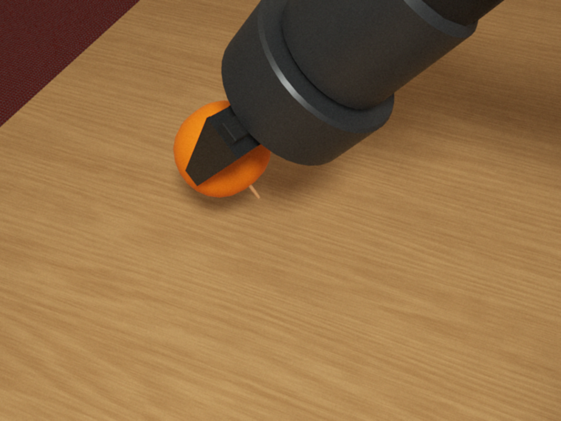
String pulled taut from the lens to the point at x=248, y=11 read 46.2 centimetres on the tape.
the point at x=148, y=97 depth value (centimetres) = 37.2
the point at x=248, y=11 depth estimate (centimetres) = 46.2
